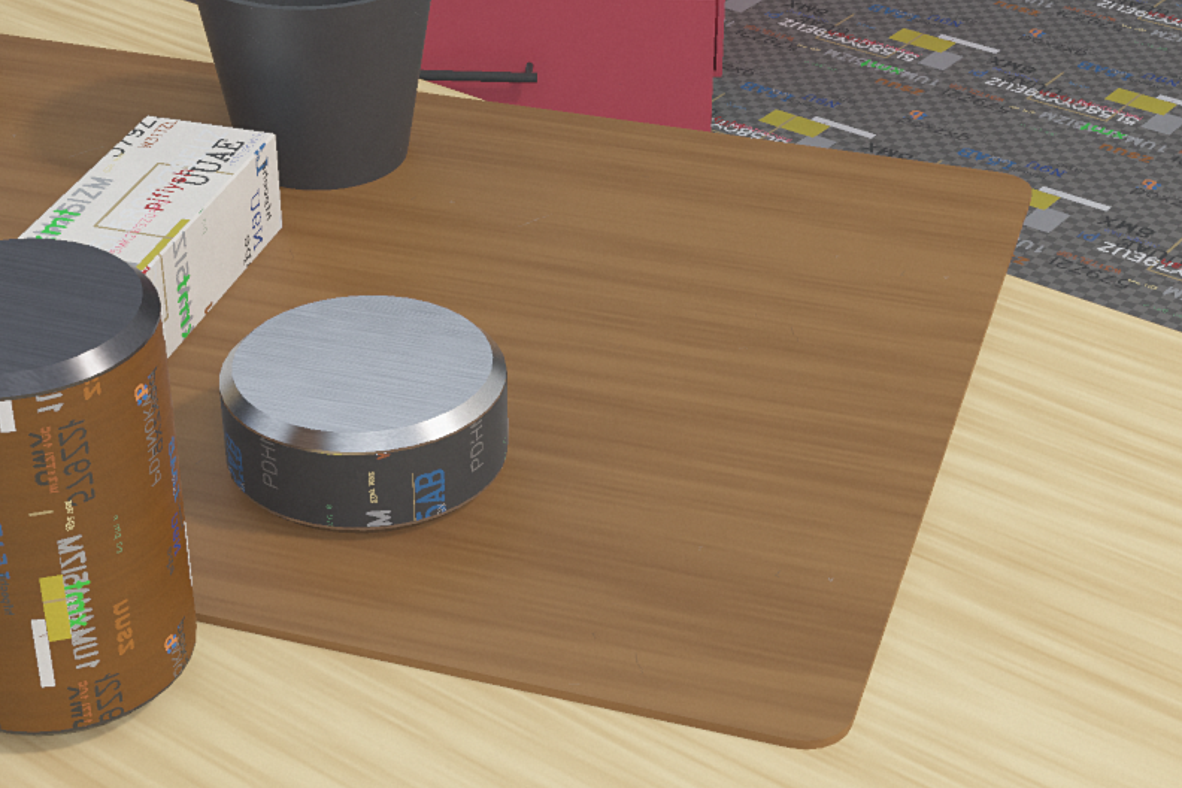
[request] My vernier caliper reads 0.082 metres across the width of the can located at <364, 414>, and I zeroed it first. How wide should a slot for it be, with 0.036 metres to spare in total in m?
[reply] 0.118
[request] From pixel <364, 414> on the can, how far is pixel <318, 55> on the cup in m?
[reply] 0.198
